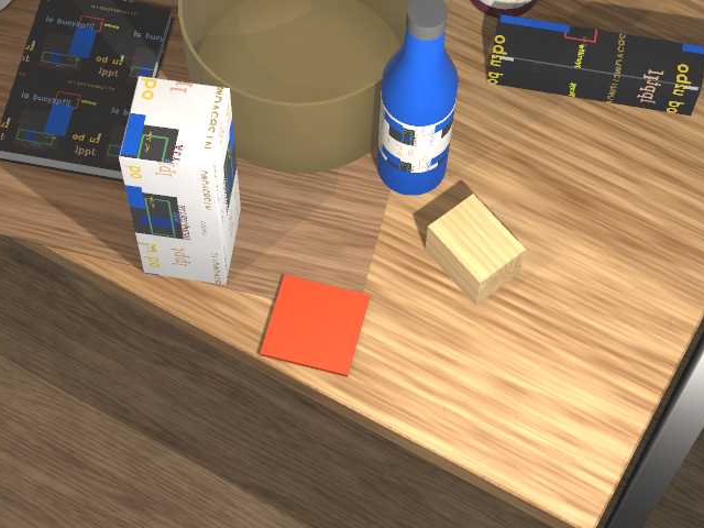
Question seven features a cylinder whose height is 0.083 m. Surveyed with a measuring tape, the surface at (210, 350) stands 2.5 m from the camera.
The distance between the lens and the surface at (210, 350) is 2.5 m.
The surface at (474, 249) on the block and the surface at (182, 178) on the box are 0.3 m apart.
